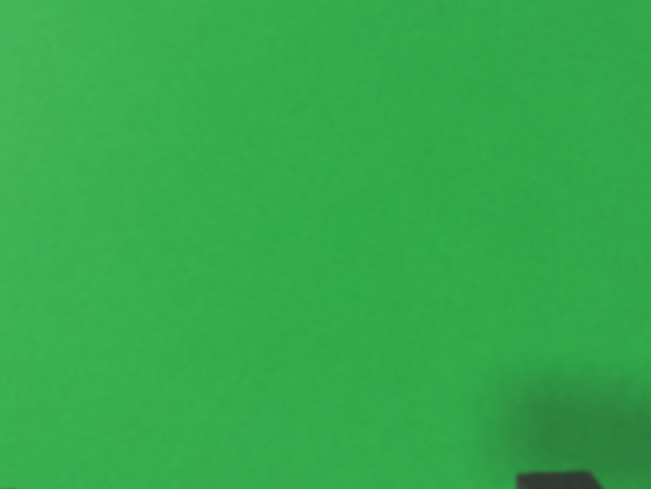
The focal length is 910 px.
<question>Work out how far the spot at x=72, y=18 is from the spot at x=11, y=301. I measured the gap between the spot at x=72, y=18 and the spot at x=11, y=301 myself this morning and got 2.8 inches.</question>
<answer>2.8 inches</answer>
